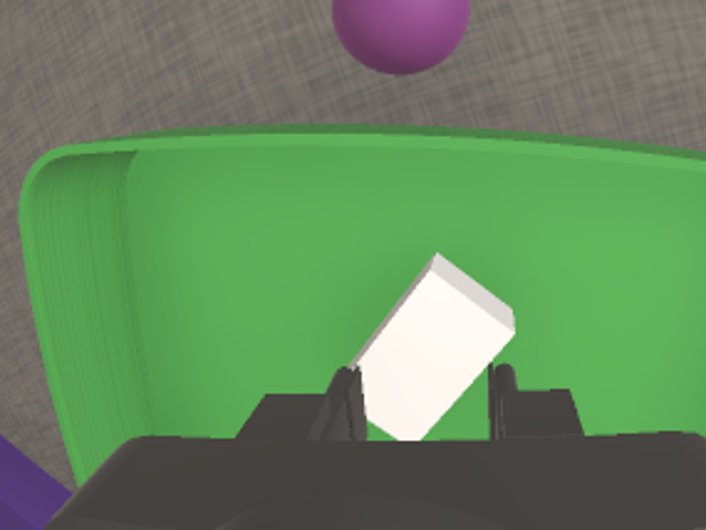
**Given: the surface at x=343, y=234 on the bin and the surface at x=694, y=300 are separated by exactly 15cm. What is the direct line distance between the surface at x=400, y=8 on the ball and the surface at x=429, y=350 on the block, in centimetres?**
12.2

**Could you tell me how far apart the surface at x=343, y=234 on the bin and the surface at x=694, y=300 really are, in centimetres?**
15

